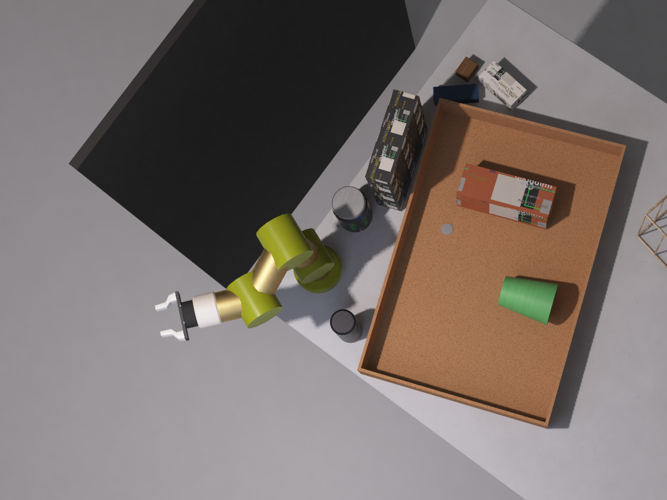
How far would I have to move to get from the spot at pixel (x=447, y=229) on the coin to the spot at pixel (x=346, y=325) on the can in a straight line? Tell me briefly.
That's roughly 0.32 m.
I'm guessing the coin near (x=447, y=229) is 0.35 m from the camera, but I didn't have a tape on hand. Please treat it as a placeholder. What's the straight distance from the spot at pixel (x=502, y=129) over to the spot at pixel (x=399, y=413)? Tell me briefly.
Close to 1.1 m.
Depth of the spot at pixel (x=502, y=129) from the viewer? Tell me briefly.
It's about 3.04 m away.
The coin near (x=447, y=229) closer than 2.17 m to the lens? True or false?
False
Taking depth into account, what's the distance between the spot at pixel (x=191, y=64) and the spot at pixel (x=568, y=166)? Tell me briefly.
Close to 0.83 m.
